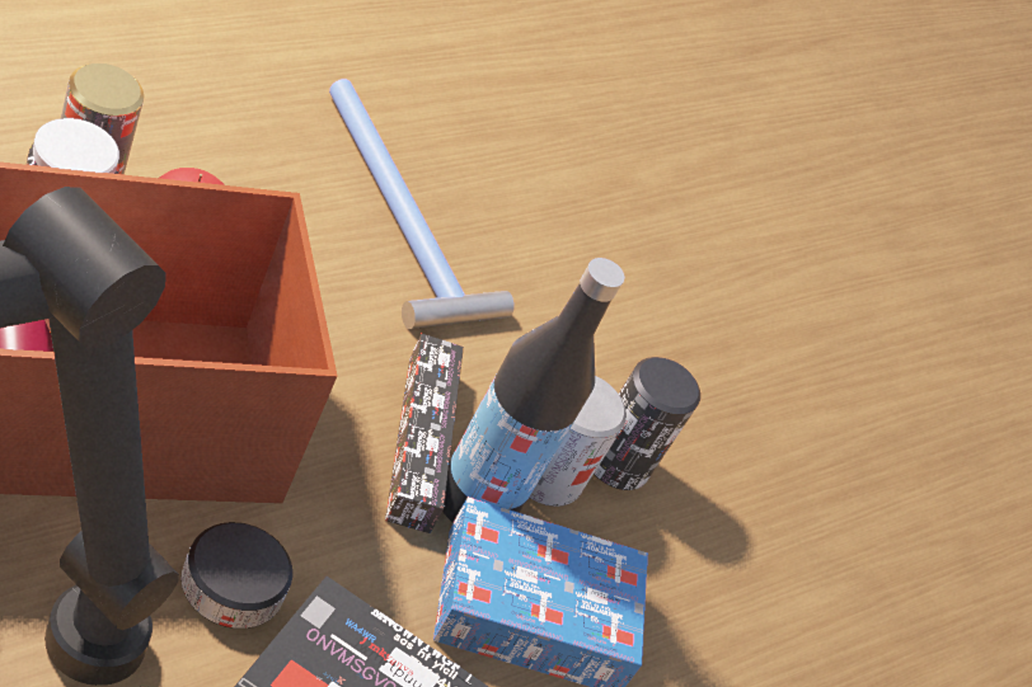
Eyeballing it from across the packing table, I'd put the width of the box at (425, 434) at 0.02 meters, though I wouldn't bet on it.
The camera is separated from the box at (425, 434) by 1.58 meters.
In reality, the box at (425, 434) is 0.05 meters wide.
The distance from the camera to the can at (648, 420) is 1.6 meters.
